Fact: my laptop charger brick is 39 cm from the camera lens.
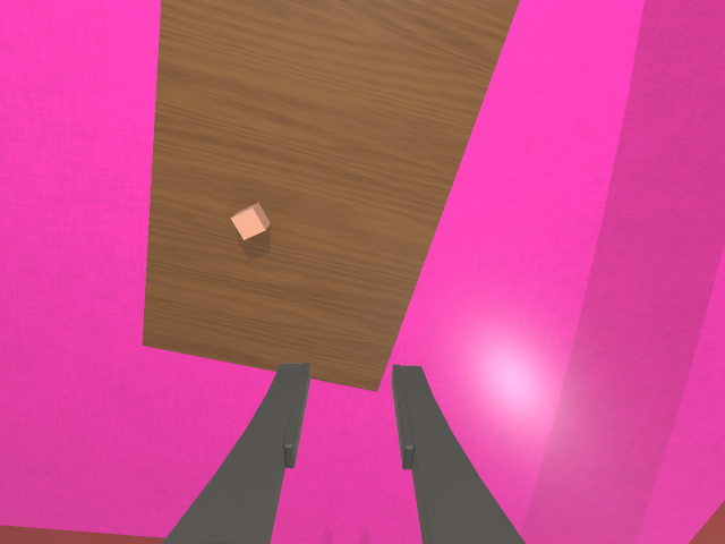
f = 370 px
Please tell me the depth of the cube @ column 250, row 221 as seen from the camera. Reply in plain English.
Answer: It's 31.5 cm away.
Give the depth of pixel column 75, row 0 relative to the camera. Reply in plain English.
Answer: The camera is 26.9 cm from pixel column 75, row 0.
